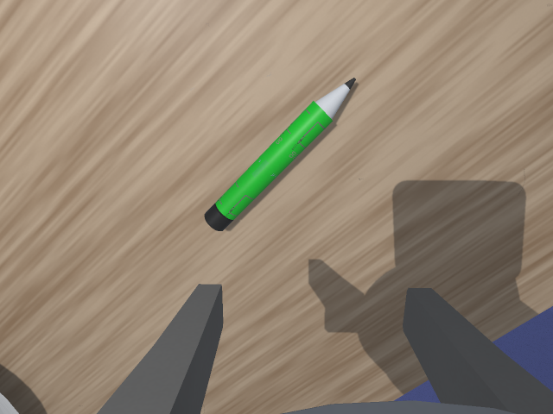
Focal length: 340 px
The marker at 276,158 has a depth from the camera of 0.182 m.
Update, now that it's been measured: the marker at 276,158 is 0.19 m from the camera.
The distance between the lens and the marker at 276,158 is 0.19 m.
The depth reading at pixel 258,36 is 0.182 m.
